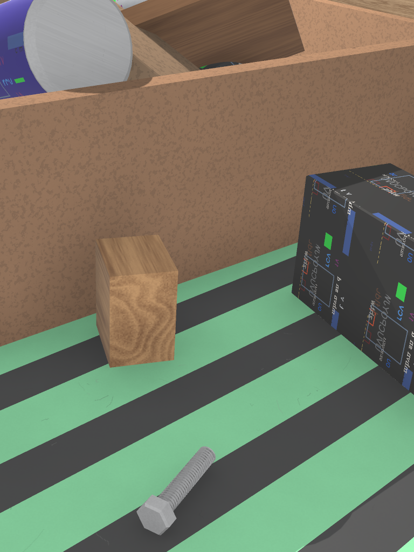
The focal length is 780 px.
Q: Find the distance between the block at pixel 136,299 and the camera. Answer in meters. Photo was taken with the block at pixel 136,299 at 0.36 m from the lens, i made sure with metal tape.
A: 0.36
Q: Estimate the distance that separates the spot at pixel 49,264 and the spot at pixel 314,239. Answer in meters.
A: 0.139
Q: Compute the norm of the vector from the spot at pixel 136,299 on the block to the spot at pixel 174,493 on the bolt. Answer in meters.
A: 0.101
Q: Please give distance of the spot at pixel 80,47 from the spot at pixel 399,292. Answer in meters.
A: 0.202
